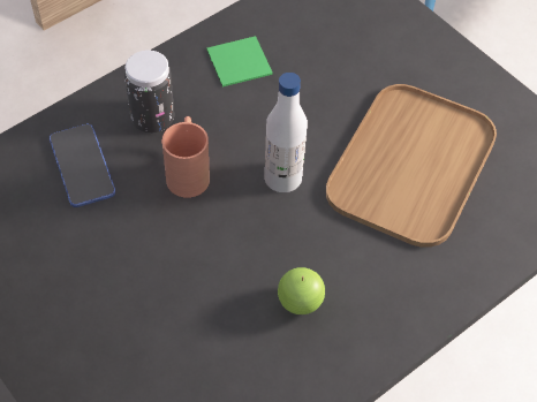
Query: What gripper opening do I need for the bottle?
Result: about 0.06 metres
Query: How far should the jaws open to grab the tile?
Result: about 0.09 metres
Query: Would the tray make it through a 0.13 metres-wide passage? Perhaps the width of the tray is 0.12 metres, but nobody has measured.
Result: no
